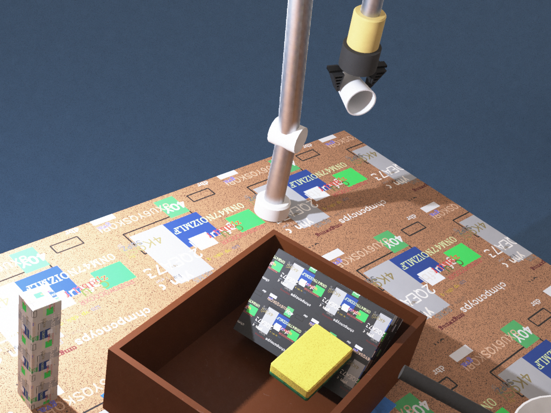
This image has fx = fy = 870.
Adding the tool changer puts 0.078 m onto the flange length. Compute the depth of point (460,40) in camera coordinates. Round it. 4.6 m
